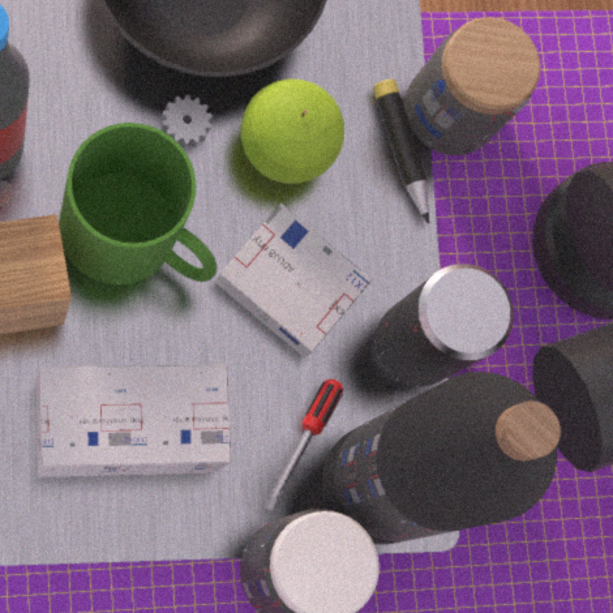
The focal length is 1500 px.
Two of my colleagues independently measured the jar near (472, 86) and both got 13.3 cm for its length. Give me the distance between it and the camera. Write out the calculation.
True size ≈ 13.3 cm (your figure)
Edges: (418, 138), (524, 33)
Size in pixels = √((524 − 418)² + (138 − 33)²) = 149 px
Distance = focal length × true size / size in pixels = 1500 × 13.3 / 149 = 133.9 cm
